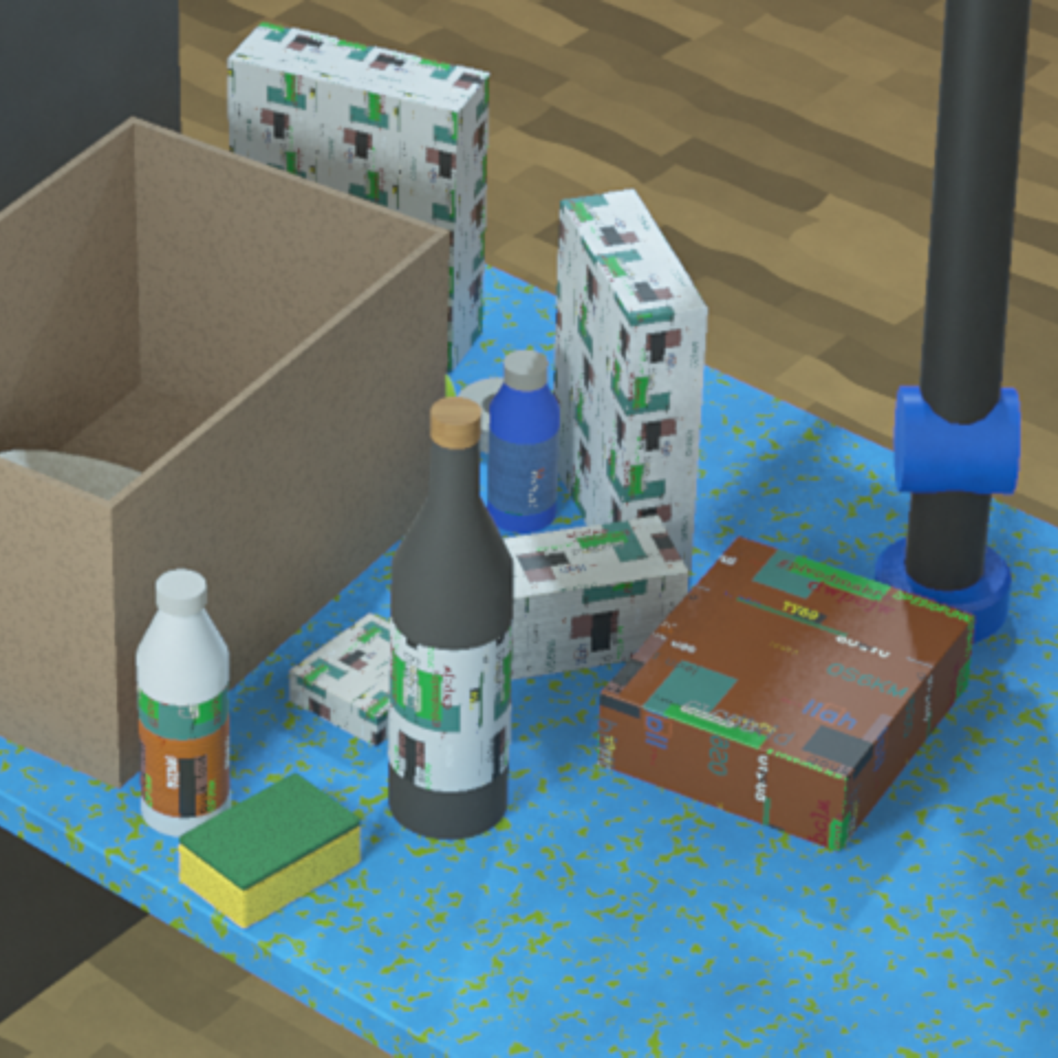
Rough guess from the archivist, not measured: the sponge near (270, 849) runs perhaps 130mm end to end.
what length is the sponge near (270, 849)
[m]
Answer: 0.11
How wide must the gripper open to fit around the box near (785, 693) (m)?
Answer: 0.19
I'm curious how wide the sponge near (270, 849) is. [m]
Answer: 0.07
